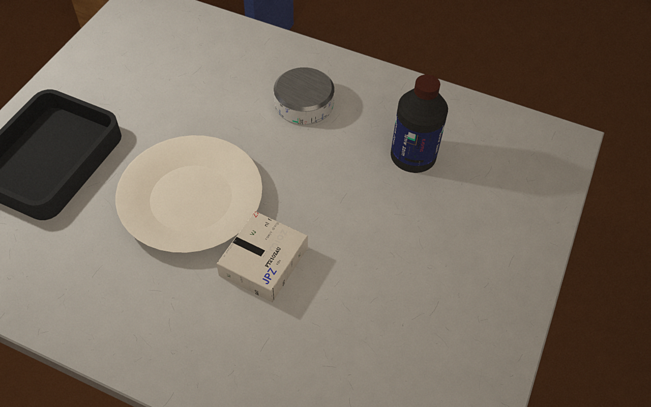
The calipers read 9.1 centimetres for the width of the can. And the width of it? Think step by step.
Physical size = 9.1 cm (your figure)
So the width is 9.1 cm.
